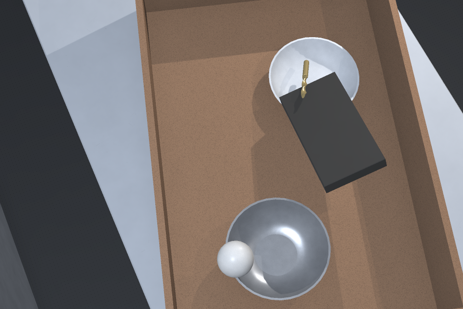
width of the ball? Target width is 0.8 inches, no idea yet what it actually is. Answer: 2 inches.
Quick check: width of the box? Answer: 3.8 inches.
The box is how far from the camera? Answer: 44.7 inches.
